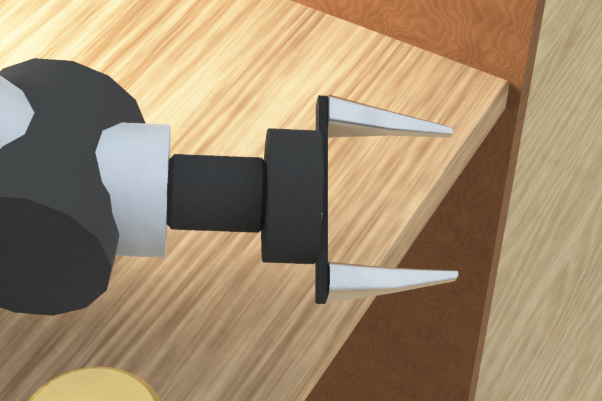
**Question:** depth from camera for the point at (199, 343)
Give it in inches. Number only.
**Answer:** 32.9

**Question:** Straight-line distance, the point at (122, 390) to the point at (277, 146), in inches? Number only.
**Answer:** 6.4

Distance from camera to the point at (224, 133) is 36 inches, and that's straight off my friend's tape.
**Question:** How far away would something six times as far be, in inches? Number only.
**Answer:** 216

